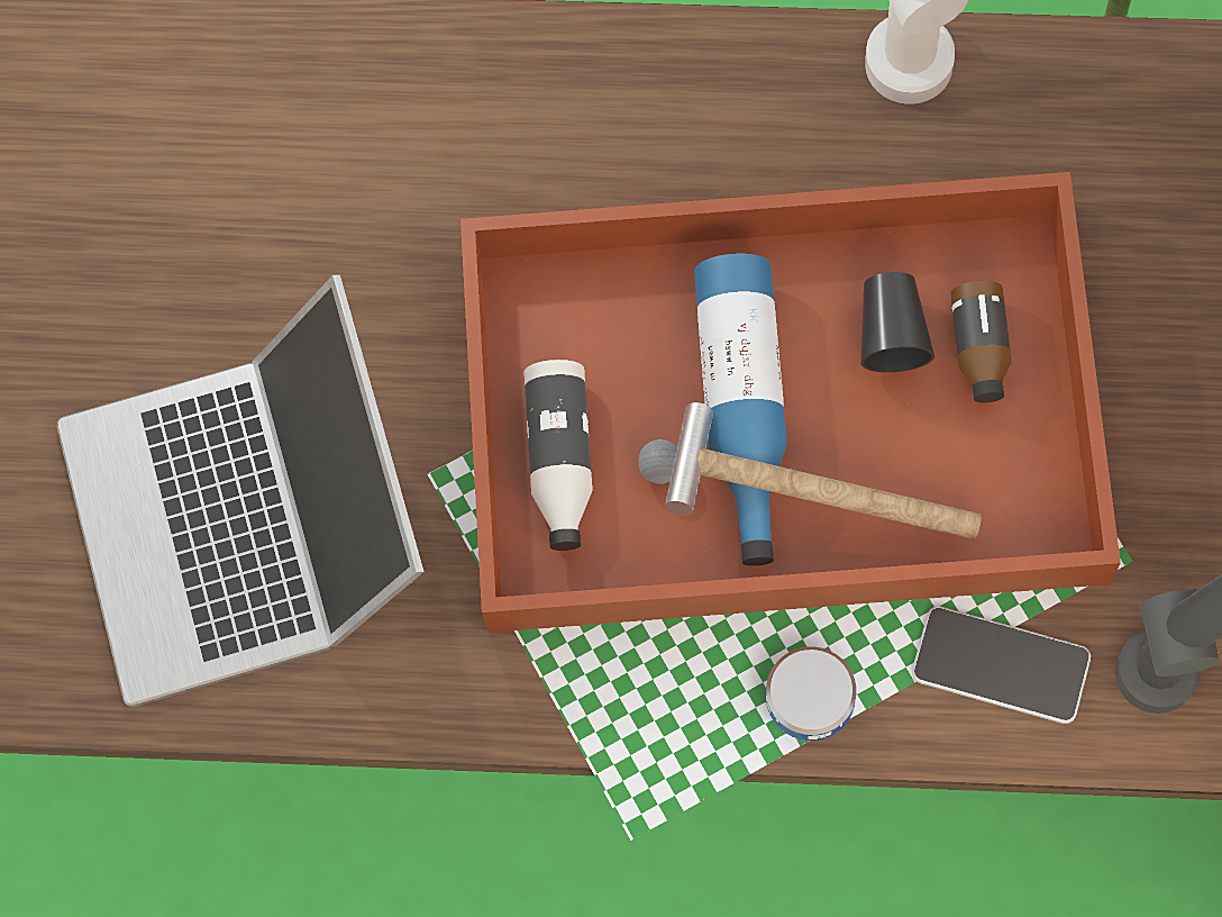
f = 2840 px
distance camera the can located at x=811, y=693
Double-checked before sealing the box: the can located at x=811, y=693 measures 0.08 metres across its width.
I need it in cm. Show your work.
True span ~ 8.0 cm (your figure)
Edge pixels: (766, 693), (856, 693)
Span in pixels = 856 - 766 = 90 px
Depth = focal length * true span / span in pixels = 2840 * 8.0 / 90 = 252.4 cm
